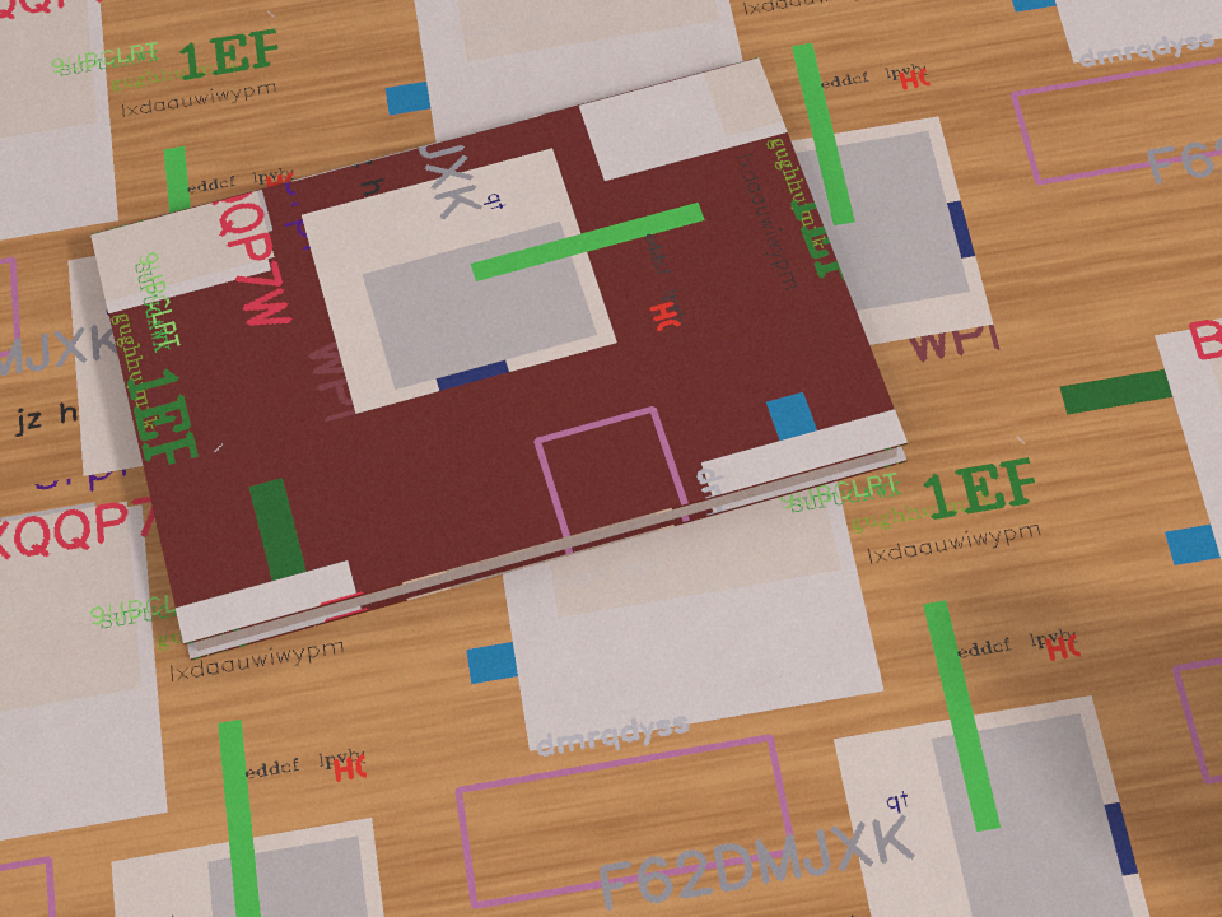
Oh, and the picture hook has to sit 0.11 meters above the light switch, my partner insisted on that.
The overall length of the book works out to 0.176 meters.
